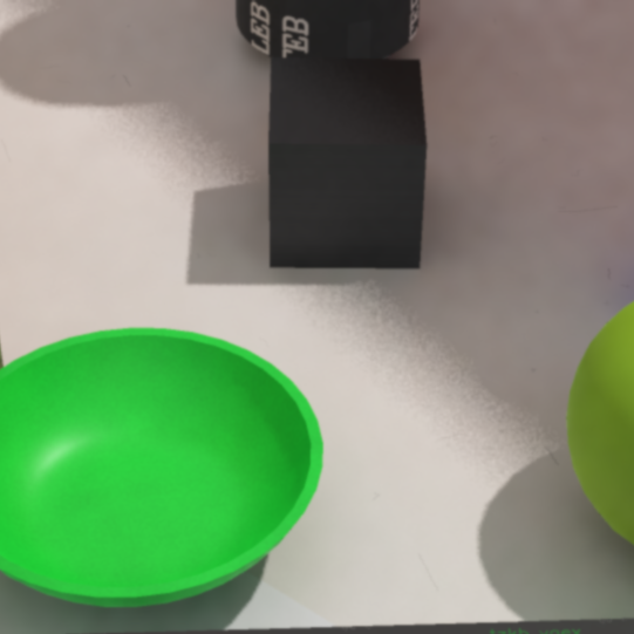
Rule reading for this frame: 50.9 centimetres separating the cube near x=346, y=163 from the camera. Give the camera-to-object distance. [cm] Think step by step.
Depth ~ 50.9 cm, as given
Answer: 50.9 cm
